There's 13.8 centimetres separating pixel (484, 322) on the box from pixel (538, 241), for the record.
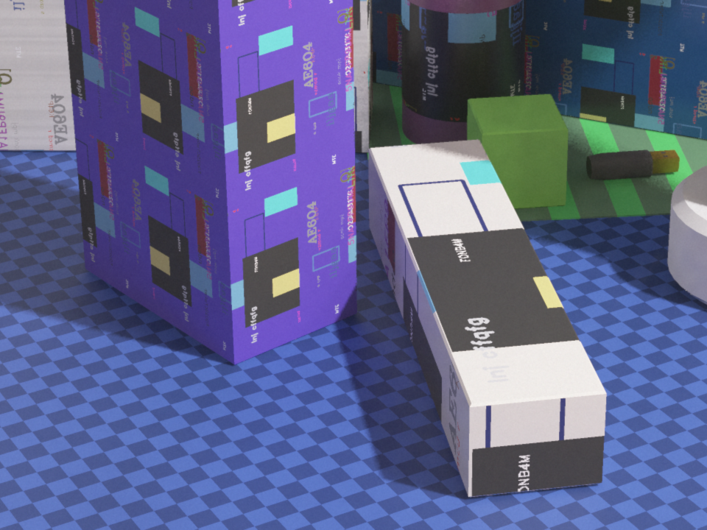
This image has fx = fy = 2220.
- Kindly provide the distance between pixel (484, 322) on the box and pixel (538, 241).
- 13.8 centimetres.
